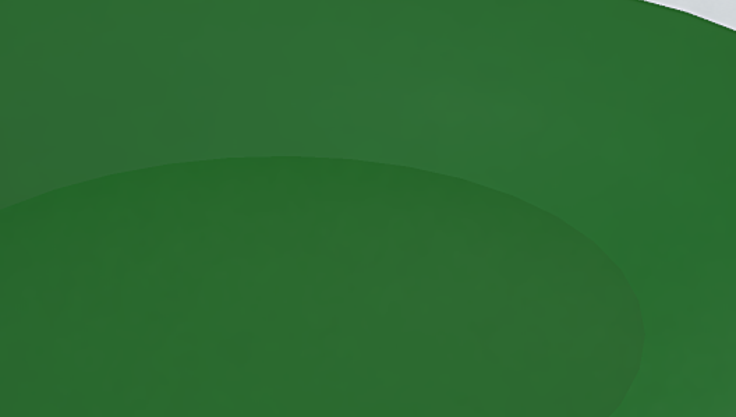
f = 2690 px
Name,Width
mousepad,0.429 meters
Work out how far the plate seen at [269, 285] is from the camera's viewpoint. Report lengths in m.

0.462

